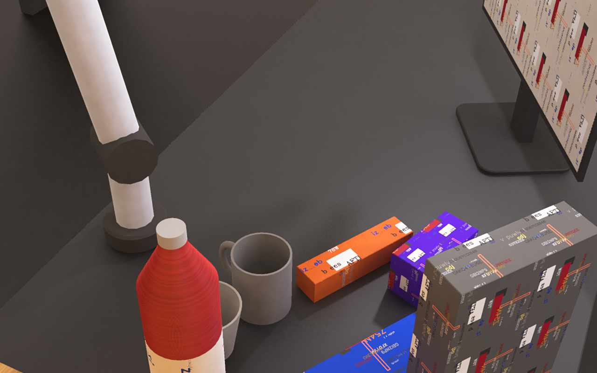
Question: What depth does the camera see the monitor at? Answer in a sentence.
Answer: I'd say 122.8 cm.

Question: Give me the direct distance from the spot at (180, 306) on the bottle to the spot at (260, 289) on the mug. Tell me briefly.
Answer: roughly 25.3 cm

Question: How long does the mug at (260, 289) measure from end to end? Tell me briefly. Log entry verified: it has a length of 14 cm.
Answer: 14 cm end to end.

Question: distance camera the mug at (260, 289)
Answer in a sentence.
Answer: The camera is 110.9 cm from the mug at (260, 289).

